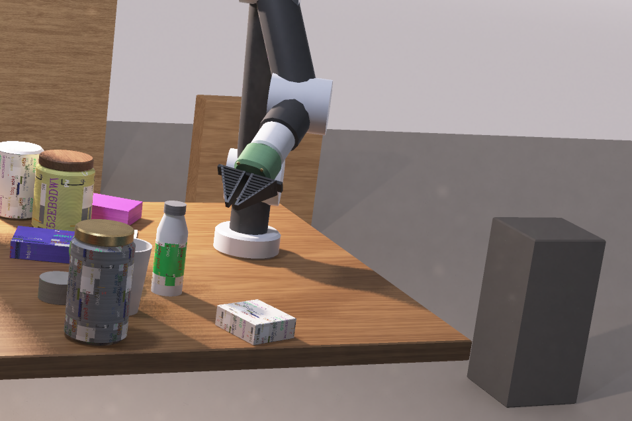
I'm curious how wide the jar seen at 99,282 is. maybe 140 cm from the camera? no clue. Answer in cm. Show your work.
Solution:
Depth ≈ 175.9 cm
Endpoints: (68, 279), (131, 285)
Size in the image = √((131 − 68)² + (285 − 279)²) = 63 px
Focal length ≈ 1450 px
Physical size = depth × size in the image / focal length = 175.9 × 63 / 1450 = 7.6 cm
